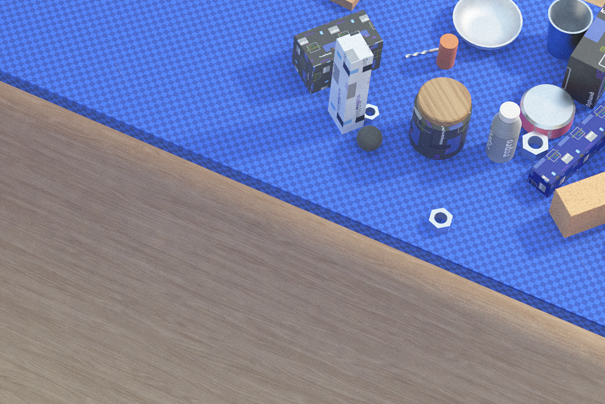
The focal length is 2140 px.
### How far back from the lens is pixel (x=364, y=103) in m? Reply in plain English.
3.22 m from the camera.

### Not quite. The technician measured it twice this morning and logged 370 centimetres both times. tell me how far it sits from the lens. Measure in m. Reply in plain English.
Based on your figure, 3.7 m.

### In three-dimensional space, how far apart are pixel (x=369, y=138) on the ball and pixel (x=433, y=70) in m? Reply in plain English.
It comes to 0.22 m.

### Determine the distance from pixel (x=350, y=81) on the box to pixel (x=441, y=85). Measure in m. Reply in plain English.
Straight line: 0.17 m.

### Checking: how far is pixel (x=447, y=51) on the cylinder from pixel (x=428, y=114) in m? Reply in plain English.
I get 0.2 m.

